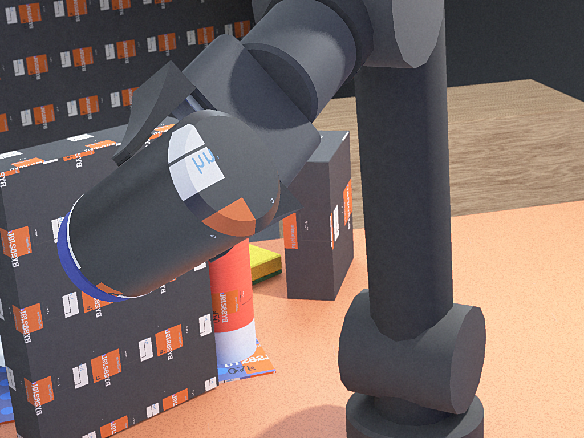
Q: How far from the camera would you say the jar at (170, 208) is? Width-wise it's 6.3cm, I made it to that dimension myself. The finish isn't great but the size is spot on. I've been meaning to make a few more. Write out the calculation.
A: Physical size = 6.3 cm (given)
Edge pixels: (128, 159), (205, 261)
Apparent size = √((205 - 128)² + (261 - 159)²) = 128 px
Focal length ≈ 1000 px
Depth = focal length × physical size / apparent size = 1000 × 6.3 / 128 = 49.2 cm
